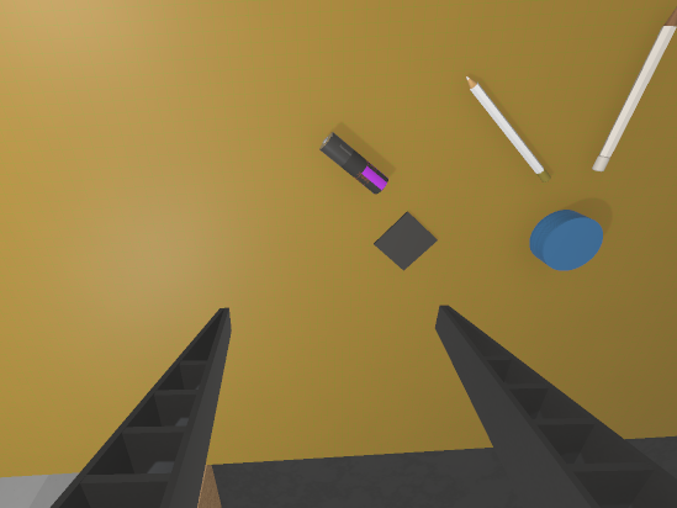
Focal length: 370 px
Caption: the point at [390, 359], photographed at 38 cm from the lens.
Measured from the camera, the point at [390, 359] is 38 cm away.
